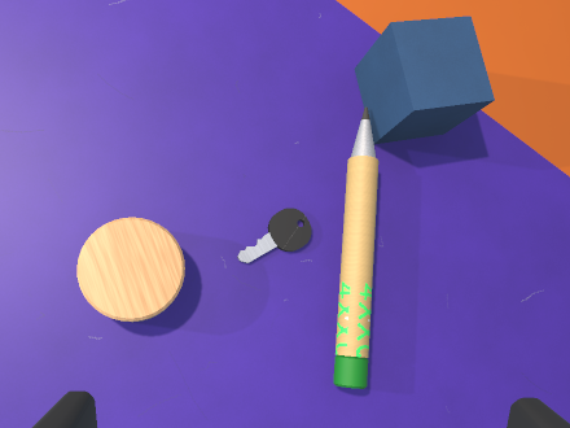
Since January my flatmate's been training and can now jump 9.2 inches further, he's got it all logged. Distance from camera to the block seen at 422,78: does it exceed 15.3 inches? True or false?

False

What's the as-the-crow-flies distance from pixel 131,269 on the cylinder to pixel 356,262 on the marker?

4.2 inches

